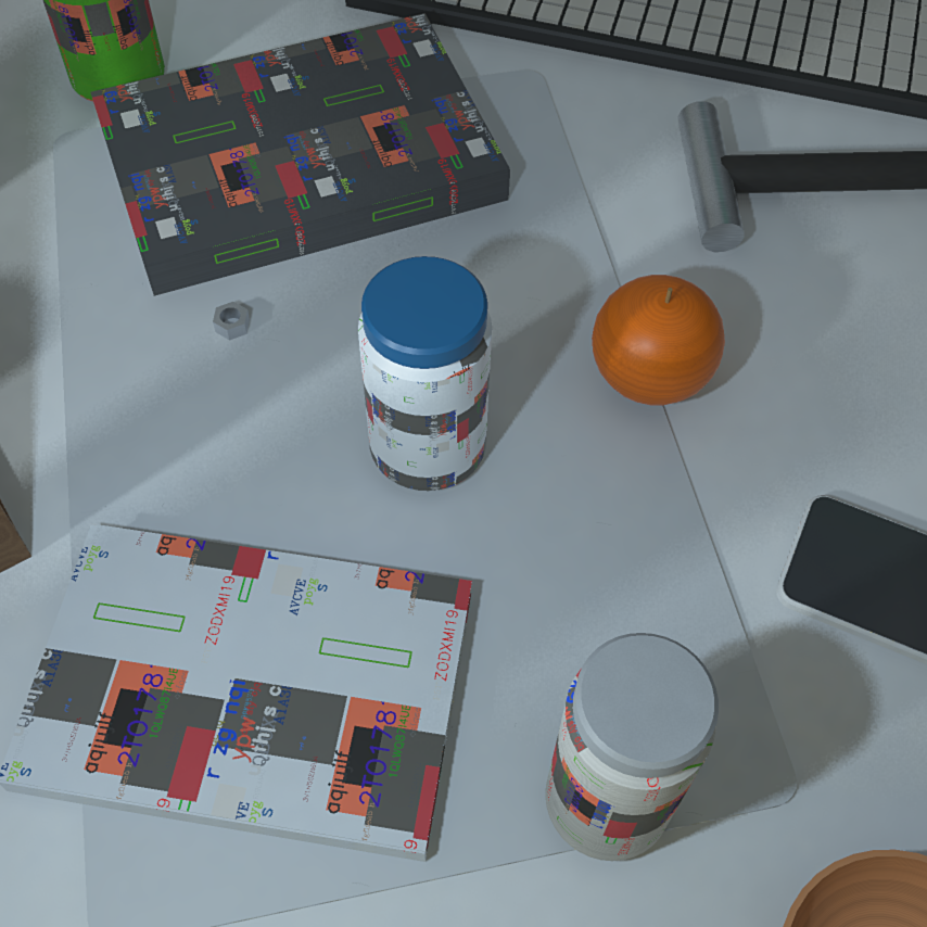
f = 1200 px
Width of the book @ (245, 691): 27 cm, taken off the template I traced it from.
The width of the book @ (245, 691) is 27 cm.
